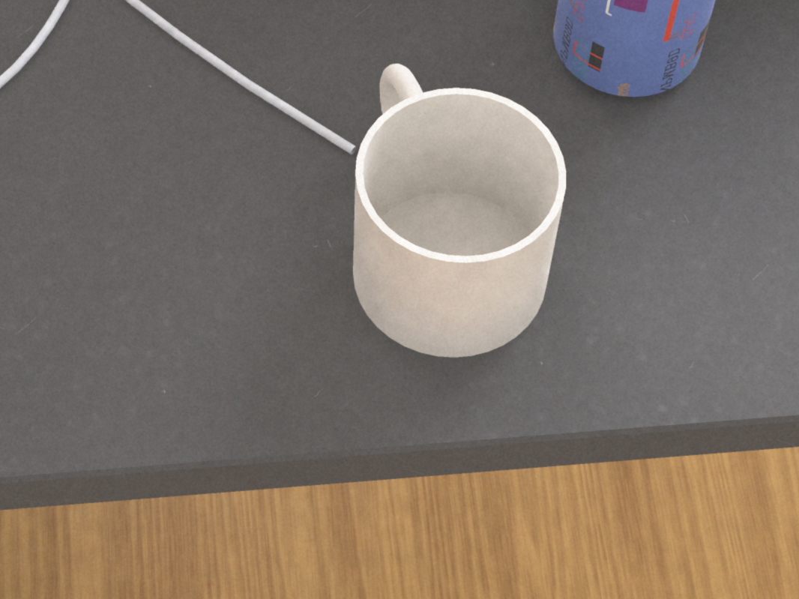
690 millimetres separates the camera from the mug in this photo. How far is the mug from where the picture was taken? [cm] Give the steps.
Depth = 69.0 cm (your figure)
So the depth is 69.0 cm.
